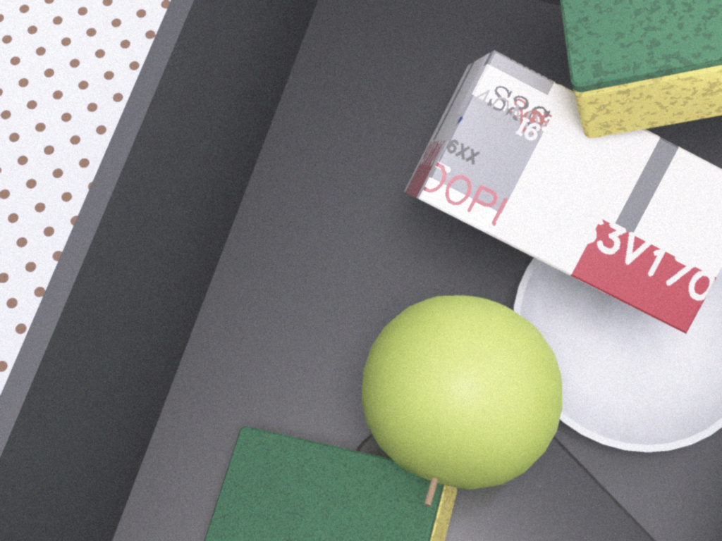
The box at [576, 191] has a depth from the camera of 406 mm.
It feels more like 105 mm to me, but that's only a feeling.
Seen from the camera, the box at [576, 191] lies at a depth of 406 mm.
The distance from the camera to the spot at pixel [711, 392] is 476 mm.
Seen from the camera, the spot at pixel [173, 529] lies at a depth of 471 mm.
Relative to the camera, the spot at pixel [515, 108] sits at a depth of 401 mm.
